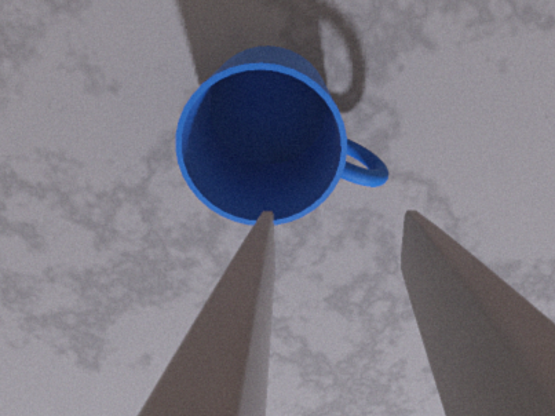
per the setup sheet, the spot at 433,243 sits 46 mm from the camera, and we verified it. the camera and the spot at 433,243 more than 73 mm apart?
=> Nope
